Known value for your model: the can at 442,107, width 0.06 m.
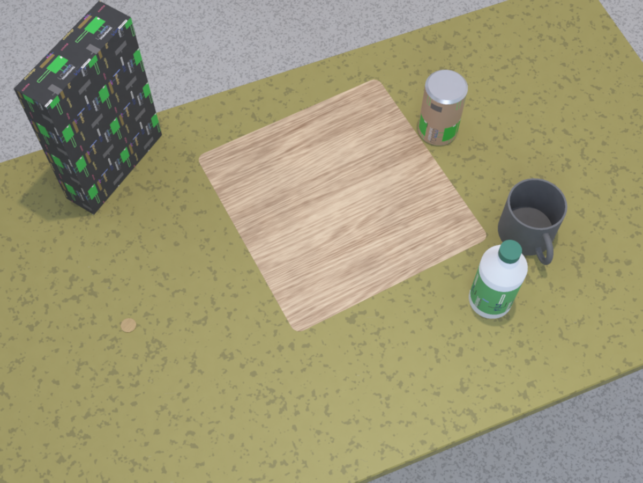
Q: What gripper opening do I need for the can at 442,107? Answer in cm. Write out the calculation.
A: Actual span ≈ 6.0 cm (your figure)
There's nothing to calculate: the width is 6.0 cm.
